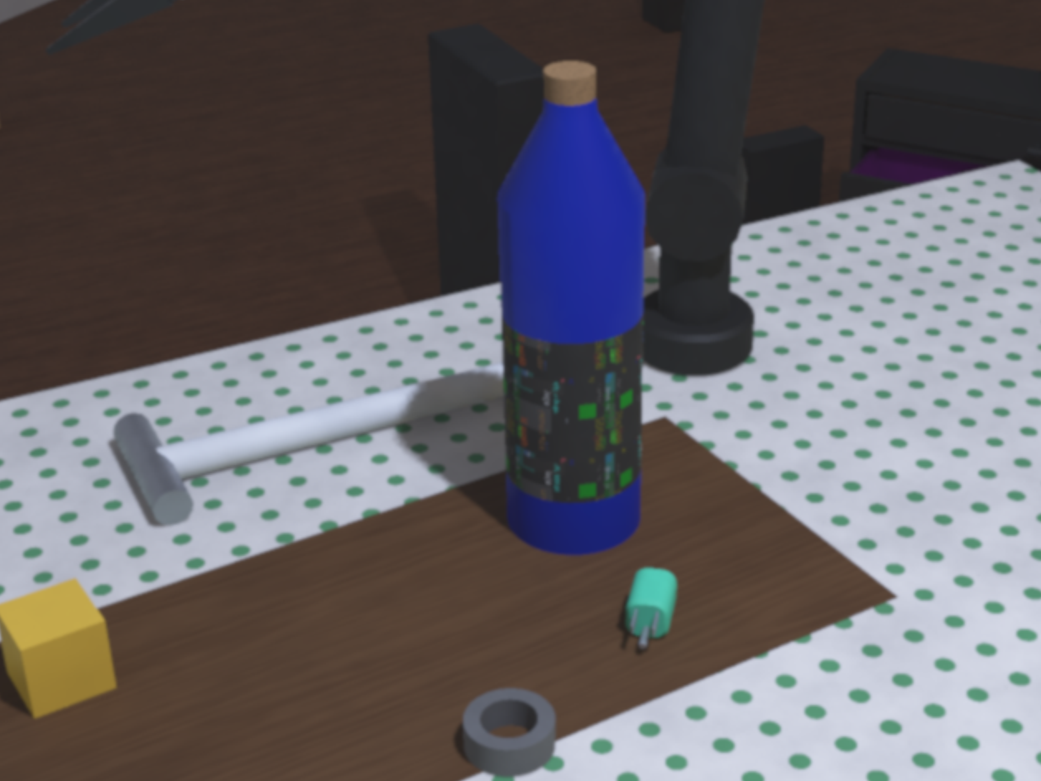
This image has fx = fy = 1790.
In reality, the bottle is 8.5 cm wide.
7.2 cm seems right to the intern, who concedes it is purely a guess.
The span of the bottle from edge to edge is 8.5 cm.
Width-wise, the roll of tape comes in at 5 cm.
